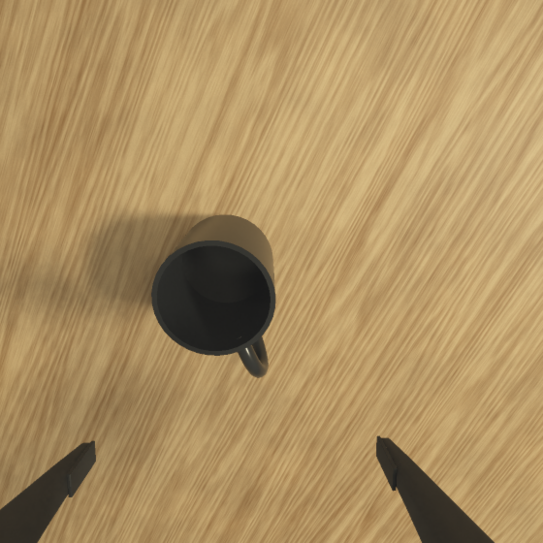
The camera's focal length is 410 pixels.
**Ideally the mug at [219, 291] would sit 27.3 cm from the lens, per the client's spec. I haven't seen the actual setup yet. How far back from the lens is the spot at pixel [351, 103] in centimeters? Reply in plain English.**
That's 27 cm.

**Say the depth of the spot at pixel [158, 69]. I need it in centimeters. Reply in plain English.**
26.2 cm or so.

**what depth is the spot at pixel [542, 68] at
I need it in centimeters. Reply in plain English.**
About 26.6 cm from the camera.

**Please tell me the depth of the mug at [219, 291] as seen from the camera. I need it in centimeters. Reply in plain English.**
The depth is 30.5 cm.

